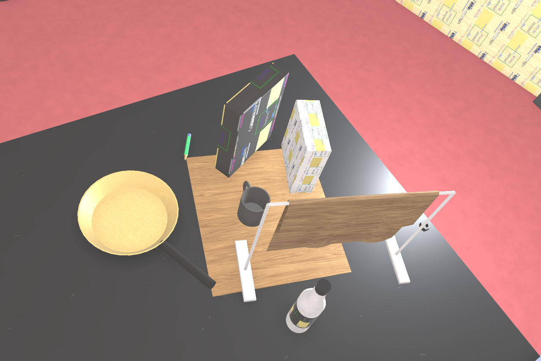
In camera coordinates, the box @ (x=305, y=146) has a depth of 48 inches.
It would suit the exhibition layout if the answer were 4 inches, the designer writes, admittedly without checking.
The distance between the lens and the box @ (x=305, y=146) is 48 inches.
